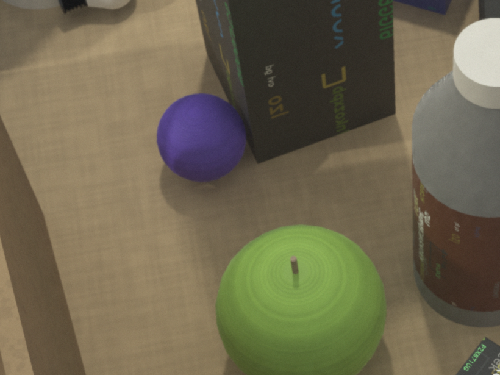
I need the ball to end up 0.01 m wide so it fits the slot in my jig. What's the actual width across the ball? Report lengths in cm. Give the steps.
Depth ≈ 63.7 cm
Opposite edges: (157, 137), (245, 137)
Size in the image = 245 - 157 = 88 px
Focal length ≈ 1440 px
True size = depth · size in the image / focal length = 63.7 · 88 / 1440 = 3.9 cm
